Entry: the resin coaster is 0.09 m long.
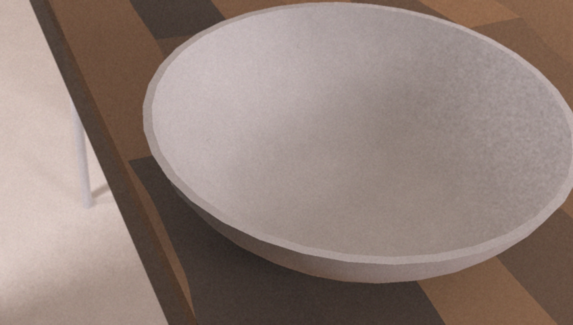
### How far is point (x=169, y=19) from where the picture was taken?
about 0.42 m

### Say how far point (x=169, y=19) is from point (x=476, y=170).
about 0.17 m

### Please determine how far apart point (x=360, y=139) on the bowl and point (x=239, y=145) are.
about 0.05 m

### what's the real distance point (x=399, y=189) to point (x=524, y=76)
about 0.06 m

